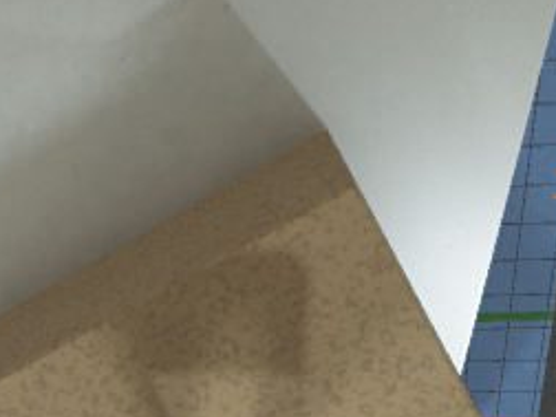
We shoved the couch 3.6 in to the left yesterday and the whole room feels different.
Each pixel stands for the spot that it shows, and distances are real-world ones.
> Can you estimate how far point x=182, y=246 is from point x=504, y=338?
around 3.9 in
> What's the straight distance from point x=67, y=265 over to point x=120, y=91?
around 1.9 in
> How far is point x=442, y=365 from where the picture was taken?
around 4.9 in
